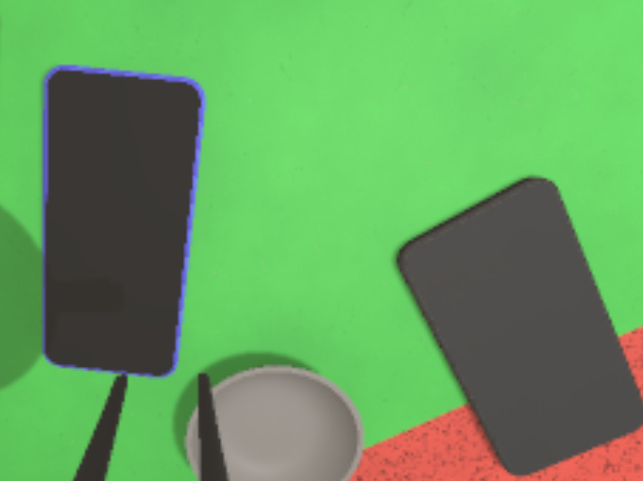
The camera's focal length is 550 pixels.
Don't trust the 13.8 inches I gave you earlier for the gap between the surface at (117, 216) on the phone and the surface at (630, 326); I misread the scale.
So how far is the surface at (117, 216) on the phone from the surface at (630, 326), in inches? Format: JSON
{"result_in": 10.2}
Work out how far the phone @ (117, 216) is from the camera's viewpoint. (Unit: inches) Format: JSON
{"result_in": 9.7}
